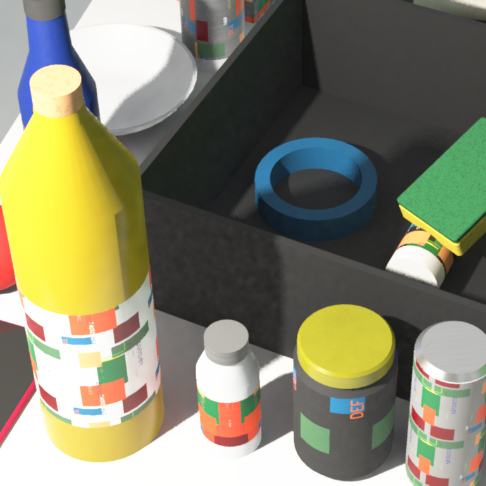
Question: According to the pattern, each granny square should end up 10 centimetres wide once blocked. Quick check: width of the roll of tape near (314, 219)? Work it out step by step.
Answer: Distance ≈ 124.2 cm
Edges: (255, 189), (376, 189)
Size in the image = 376 − 255 = 121 px
Focal length ≈ 1520 px
Real size = distance × size in the image / focal length = 124.2 × 121 / 1520 = 9.9 cm
